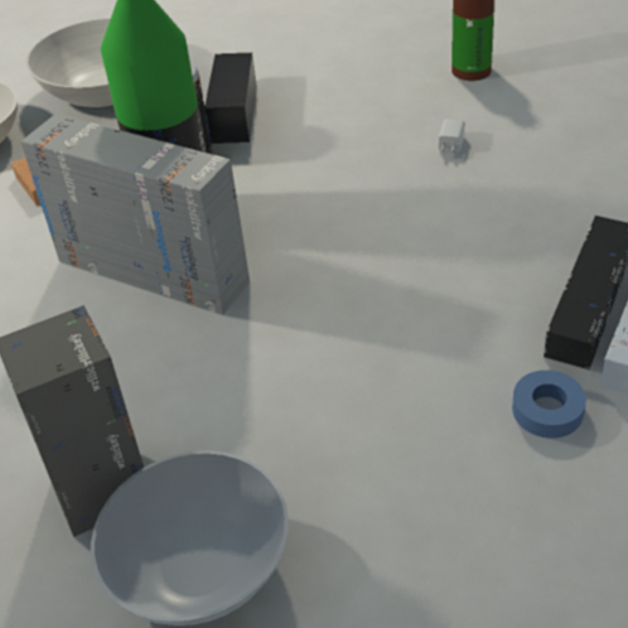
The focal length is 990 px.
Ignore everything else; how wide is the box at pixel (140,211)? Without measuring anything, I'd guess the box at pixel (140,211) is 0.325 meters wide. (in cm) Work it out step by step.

Depth ~ 104.4 cm
Endpoints: (36, 187), (242, 241)
Span in the image = sqrt((242 - 36)**2 + (241 - 187)**2) = 213 px
True span = depth * span in the image / focal length = 104.4 * 213 / 990 = 22.5 cm
